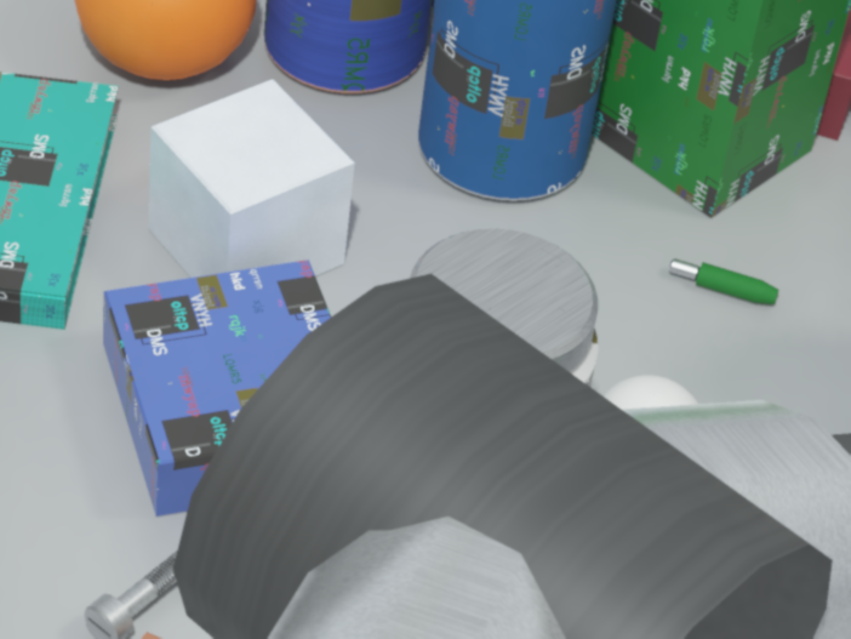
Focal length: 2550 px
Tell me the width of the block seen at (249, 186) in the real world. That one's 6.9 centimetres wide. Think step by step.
Physical size ≈ 6.9 cm (as stated)
So the width is 6.9 cm.
